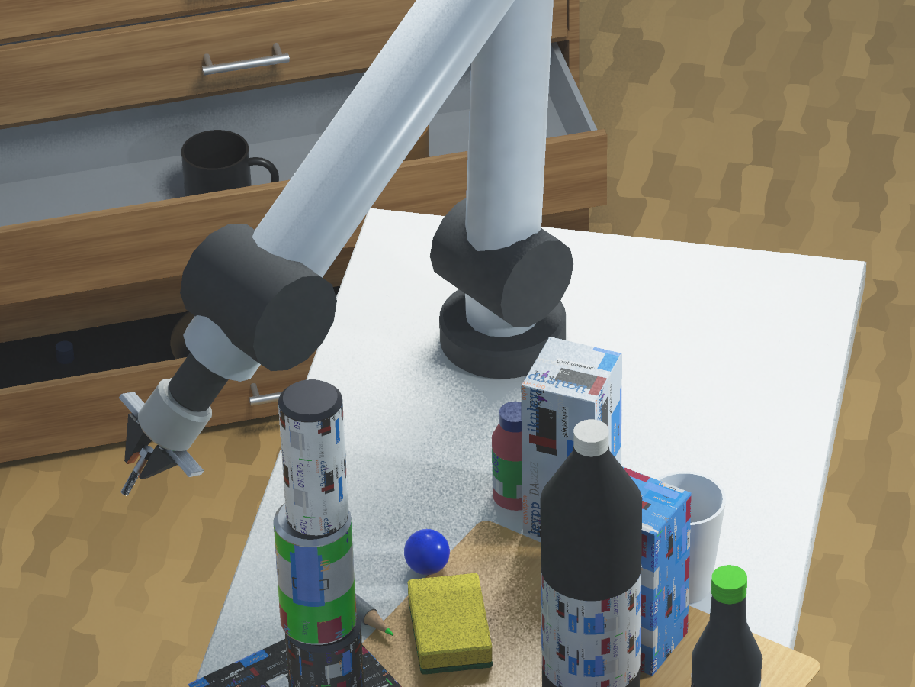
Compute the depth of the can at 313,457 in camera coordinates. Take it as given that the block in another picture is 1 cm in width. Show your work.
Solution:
Physical size ≈ 5.2 cm
Edge pixels: (282, 459), (345, 456)
Size in pixels = √((345 − 282)² + (459 − 456)²) = 63 px
Focal length ≈ 3750 px
Depth = focal length × physical size ÷ size in pixels = 3750 × 5.2 ÷ 63 = 309.5 cm
